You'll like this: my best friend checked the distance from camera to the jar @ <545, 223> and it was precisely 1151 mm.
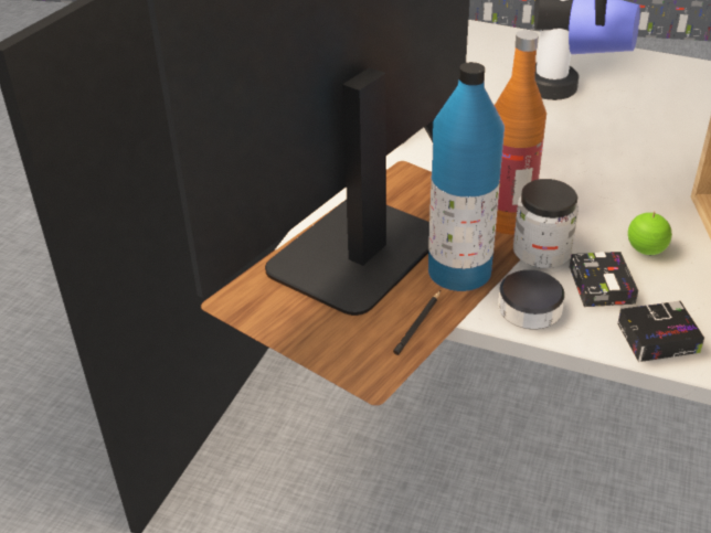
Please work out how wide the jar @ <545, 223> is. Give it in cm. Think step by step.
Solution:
Distance = 115.1 cm (your figure)
Endpoints: (516, 219), (576, 227)
Size in the image = sqrt((576 - 516)**2 + (227 - 219)**2) = 61 px
Focal length ~ 840 px
Physical size = distance * size in the image / focal length = 115.1 * 61 / 840 = 8.4 cm
